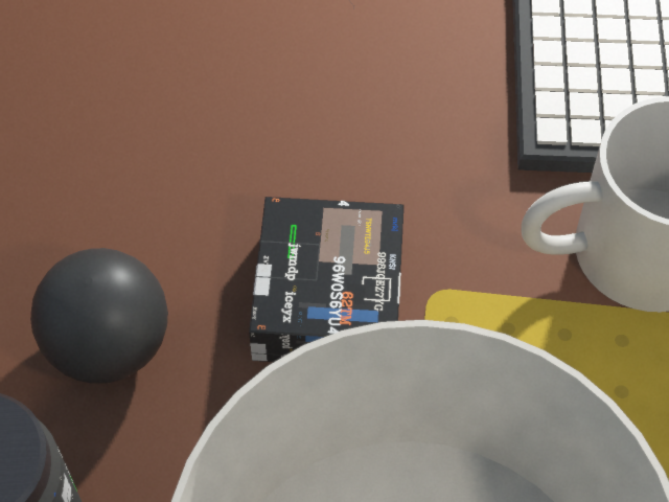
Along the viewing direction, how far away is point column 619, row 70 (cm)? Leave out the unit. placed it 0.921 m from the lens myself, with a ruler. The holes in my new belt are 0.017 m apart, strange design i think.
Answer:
92.1
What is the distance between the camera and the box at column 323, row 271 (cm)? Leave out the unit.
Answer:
81.3
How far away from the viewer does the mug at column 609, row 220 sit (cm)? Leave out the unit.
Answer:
79.1
